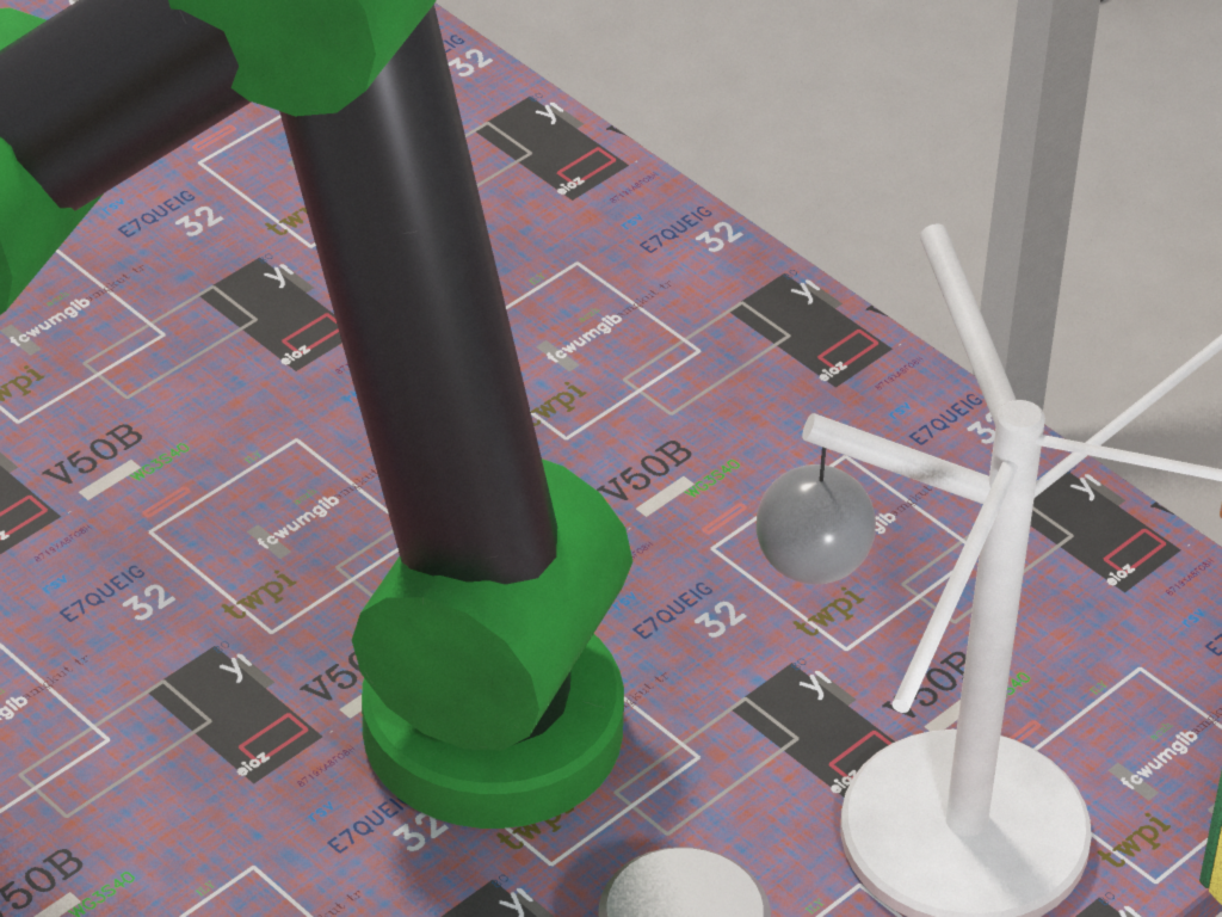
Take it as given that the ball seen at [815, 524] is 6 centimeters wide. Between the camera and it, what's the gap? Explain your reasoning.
Physical span = 6.0 cm (given)
Opposite edges: (763, 498), (869, 551)
Span in pixels = sqrt((869 - 763)^2 + (551 - 498)^2) = 119 px
Focal length ≈ 4100 px
Distance from the camera = focal length * physical span / span in pixels = 4100 * 6.0 / 119 = 206.7 cm
